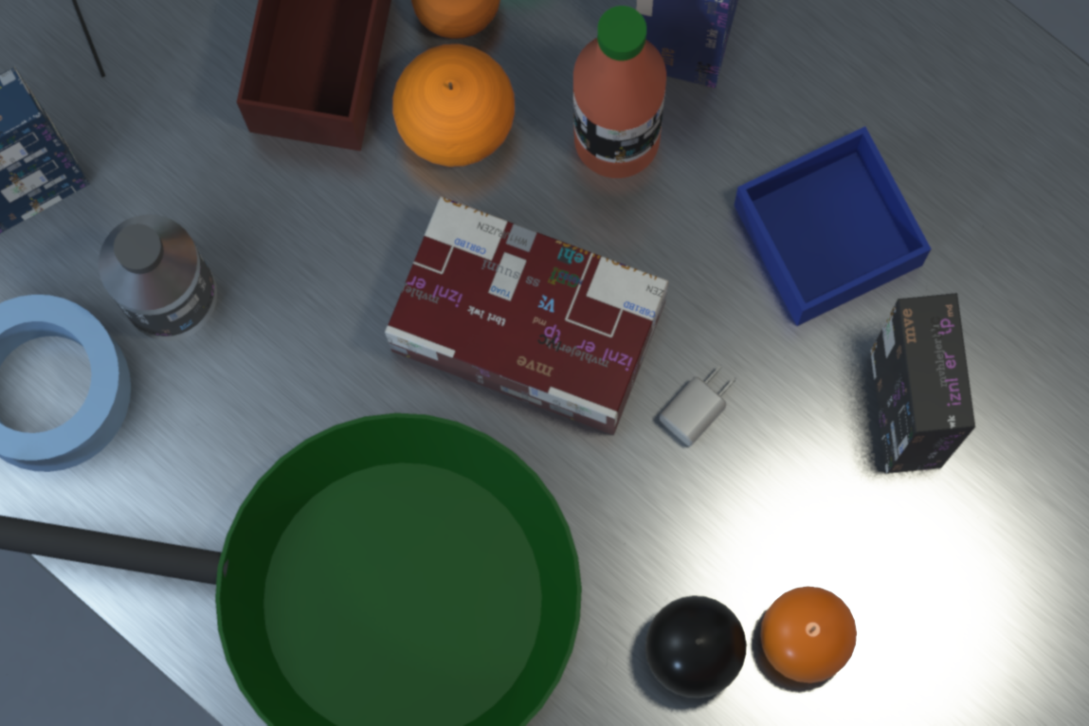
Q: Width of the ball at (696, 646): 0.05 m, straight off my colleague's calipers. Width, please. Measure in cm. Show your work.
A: True size ~ 5.0 cm, as given
There's nothing to calculate: the width is 5.0 cm.
